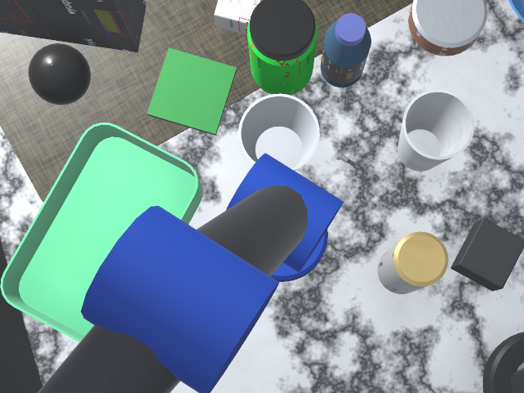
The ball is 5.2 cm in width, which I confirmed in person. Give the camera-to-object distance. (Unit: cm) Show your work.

Physical size = 5.2 cm (as stated)
Edges: (28, 74), (90, 74)
Size in pixels = 90 - 28 = 62 px
Focal length ~ 800 px
Distance = focal length * physical size / size in pixels = 800 * 5.2 / 62 = 67.1 cm
